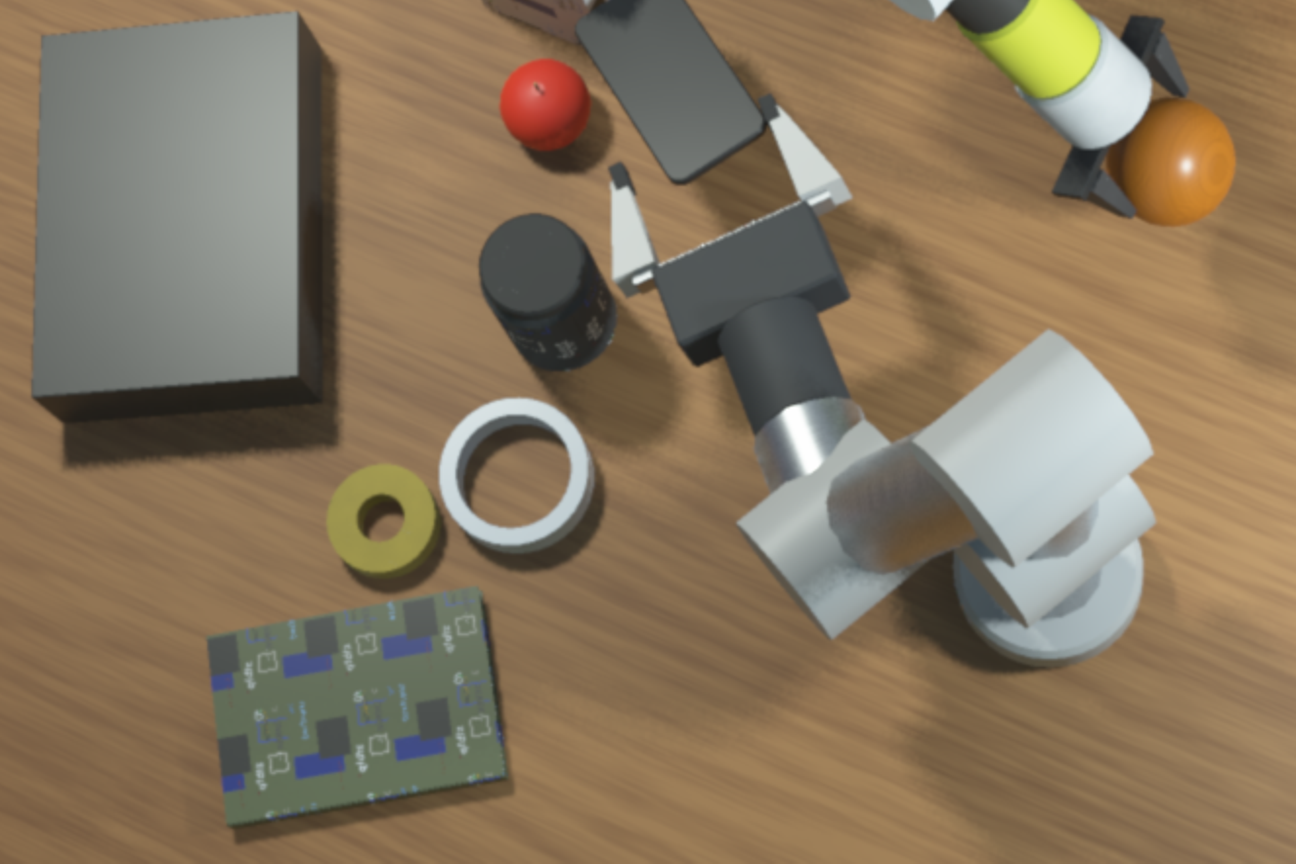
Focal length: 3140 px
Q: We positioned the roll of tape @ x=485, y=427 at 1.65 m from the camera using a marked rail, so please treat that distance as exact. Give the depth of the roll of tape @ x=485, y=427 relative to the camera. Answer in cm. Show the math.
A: Distance: about 165.0 cm (given)
There's nothing to calculate: the depth is 165.0 cm.
